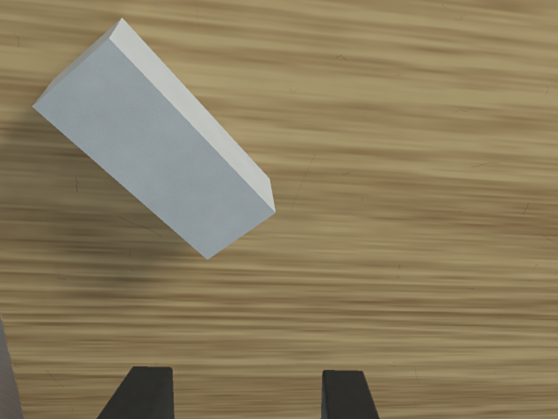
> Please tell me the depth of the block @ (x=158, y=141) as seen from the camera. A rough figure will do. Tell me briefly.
Approximately 0.22 m.
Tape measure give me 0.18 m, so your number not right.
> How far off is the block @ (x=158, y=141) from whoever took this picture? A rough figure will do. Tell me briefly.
Based on your figure, 0.18 m.
